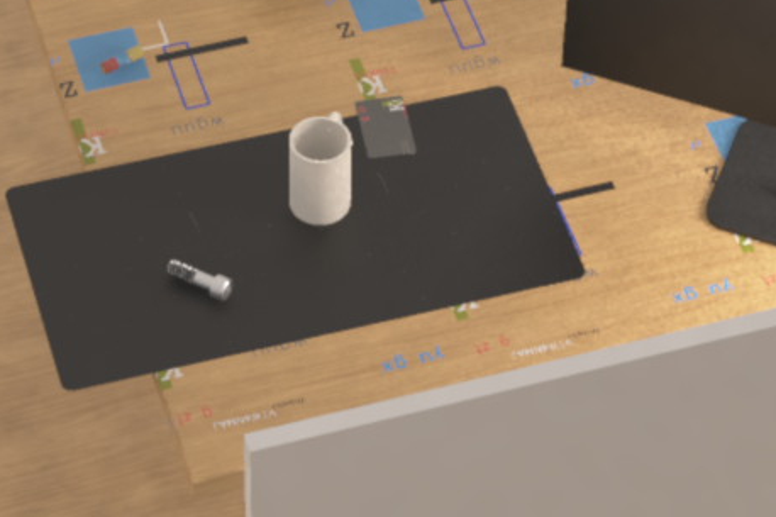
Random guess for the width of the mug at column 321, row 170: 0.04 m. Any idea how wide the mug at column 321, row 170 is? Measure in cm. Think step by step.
Distance from the camera ≈ 368.1 cm
Opposite edges: (290, 168), (349, 168)
Apparent span = 349 − 290 = 59 px
Focal length ≈ 3450 px
True span = distance from the camera × apparent span / focal length = 368.1 × 59 / 3450 = 6.3 cm
